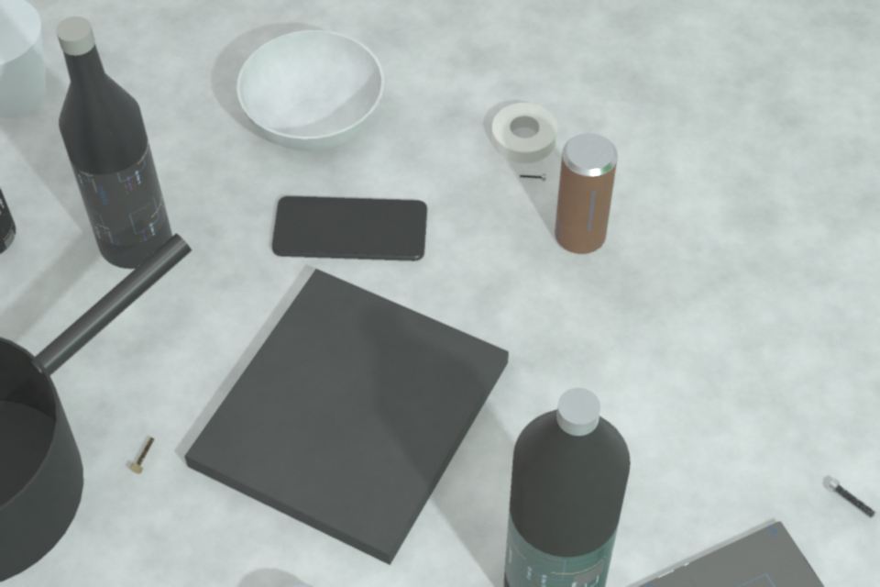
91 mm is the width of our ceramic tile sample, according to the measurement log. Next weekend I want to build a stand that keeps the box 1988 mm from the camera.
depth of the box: 1363 mm
